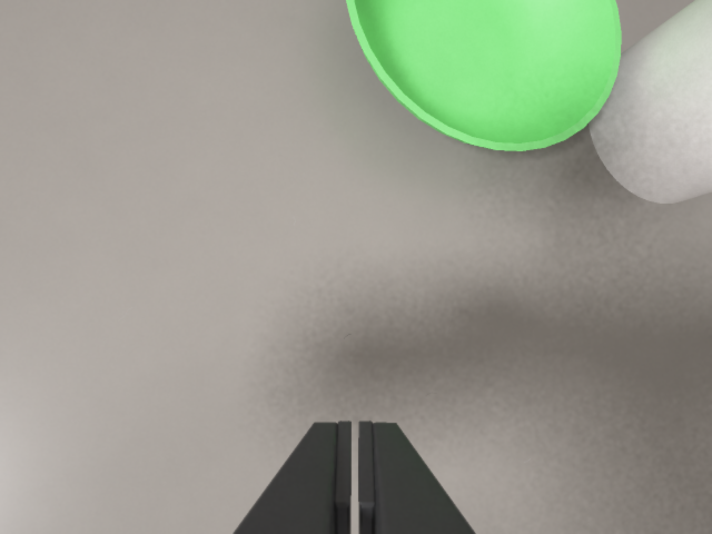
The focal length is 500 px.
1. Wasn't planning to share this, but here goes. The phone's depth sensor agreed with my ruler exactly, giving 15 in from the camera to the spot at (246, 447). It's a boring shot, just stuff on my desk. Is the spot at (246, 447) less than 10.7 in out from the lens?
no
